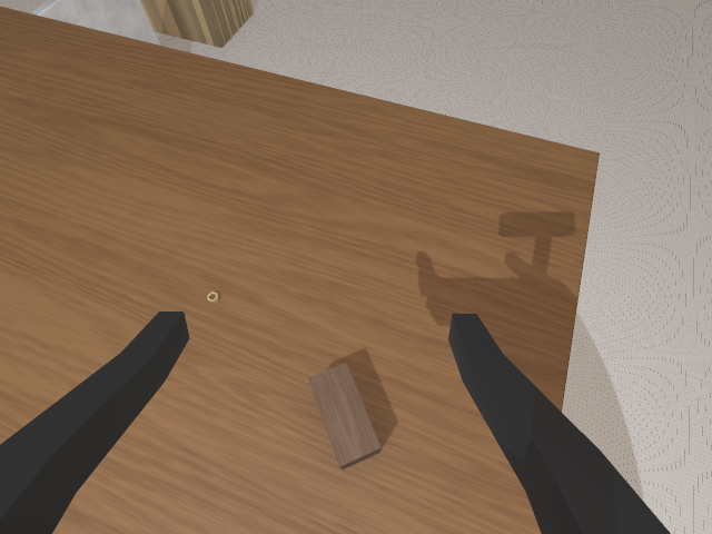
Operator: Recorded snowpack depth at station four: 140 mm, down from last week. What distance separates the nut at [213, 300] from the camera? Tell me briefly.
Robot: I'd say 521 mm.
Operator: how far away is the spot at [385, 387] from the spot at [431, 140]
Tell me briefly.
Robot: That's roughly 407 mm.
